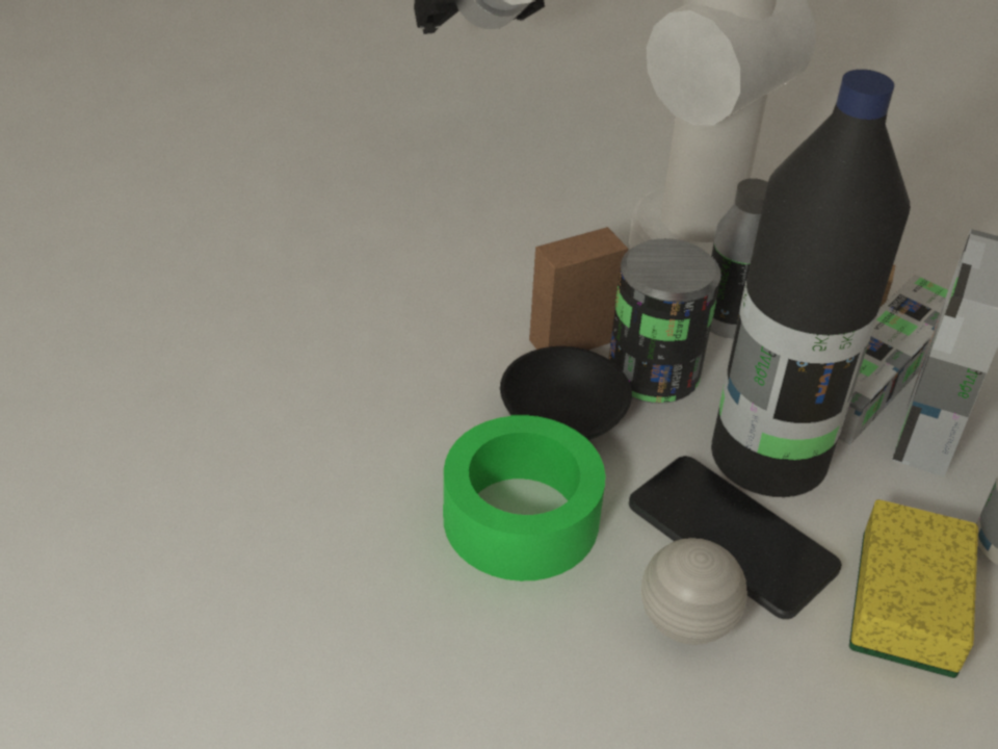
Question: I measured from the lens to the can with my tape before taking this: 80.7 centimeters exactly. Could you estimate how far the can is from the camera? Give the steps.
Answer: Distance from the camera = 80.7 cm (from the question)
There's nothing to calculate: the depth is 80.7 cm.
